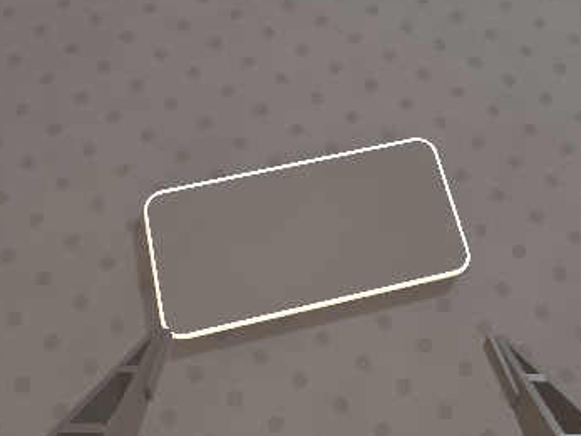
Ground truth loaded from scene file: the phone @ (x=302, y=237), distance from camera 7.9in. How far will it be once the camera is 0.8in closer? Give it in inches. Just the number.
7.1
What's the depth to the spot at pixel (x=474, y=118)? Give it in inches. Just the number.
8.9
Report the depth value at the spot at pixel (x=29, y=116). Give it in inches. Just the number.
8.8
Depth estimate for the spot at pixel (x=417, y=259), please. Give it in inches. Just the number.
7.8
